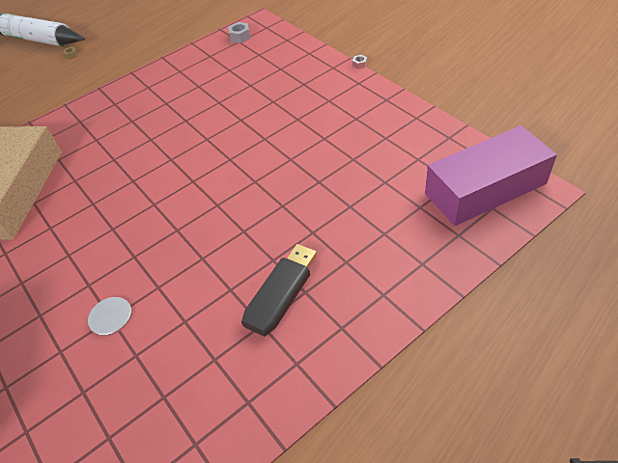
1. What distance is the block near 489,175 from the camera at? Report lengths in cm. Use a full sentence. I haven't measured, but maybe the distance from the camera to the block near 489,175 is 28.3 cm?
The depth of the block near 489,175 is 28.6 cm.
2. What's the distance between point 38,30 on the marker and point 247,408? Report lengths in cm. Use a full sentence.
Measured point to point, point 38,30 on the marker and point 247,408 are 38.3 cm apart.
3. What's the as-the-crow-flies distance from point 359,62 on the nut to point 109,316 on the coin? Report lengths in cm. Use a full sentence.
Going straight from point 359,62 on the nut to point 109,316 on the coin covers 24.7 cm.
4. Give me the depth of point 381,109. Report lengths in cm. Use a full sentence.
The depth of point 381,109 is 36.5 cm.
